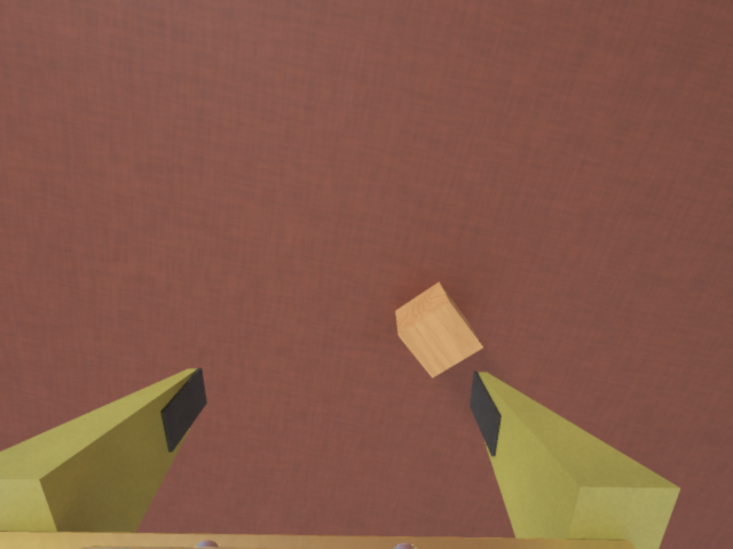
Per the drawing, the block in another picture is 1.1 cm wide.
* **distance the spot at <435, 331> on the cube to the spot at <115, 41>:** 21.3 cm
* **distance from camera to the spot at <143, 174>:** 18.1 cm
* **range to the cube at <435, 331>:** 16.9 cm
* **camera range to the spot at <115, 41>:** 16.2 cm
